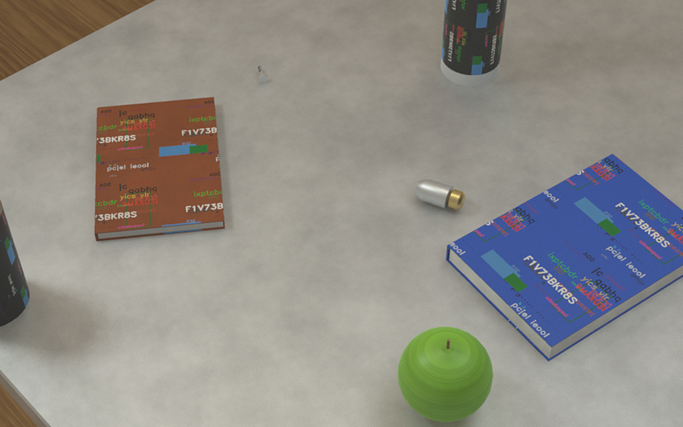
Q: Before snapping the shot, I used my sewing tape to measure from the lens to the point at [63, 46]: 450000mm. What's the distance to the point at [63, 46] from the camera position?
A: Roughly 2374mm. The 450000mm figure must have the wrong number or unit.
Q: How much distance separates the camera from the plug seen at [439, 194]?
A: 1111mm.
